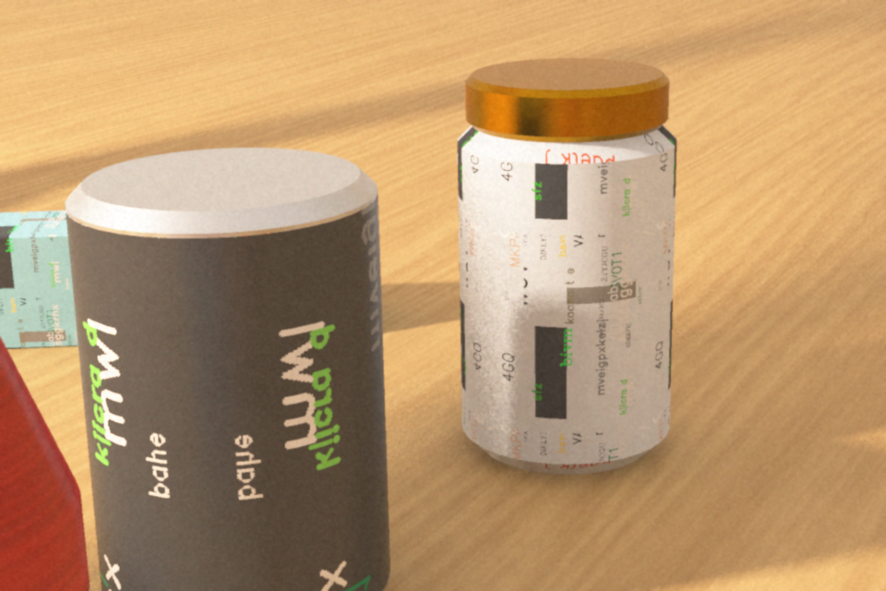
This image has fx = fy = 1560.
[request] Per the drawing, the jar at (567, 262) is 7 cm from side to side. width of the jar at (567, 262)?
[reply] 7 cm
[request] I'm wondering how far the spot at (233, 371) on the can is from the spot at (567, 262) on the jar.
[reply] Approximately 14.3 cm
